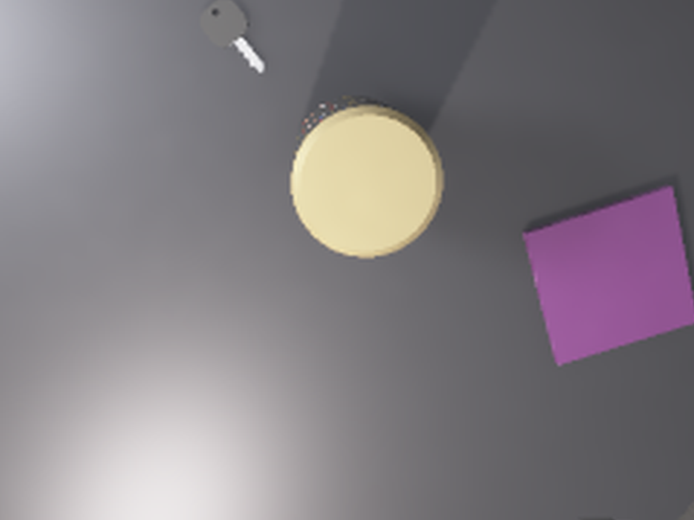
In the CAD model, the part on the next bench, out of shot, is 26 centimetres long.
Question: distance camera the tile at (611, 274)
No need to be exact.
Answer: Roughly 47 centimetres.

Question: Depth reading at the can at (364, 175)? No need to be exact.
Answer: It's about 34 centimetres away.

